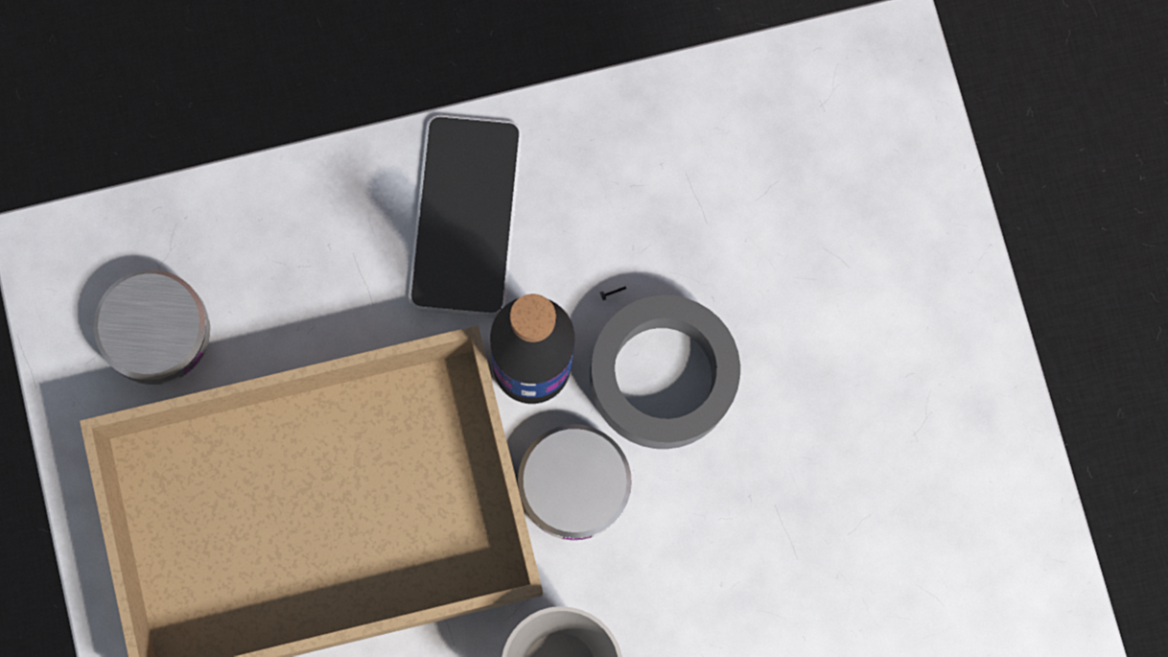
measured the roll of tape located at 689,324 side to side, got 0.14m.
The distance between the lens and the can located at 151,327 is 2.08m.
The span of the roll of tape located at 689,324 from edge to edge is 0.14m.
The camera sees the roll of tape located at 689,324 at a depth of 2.06m.
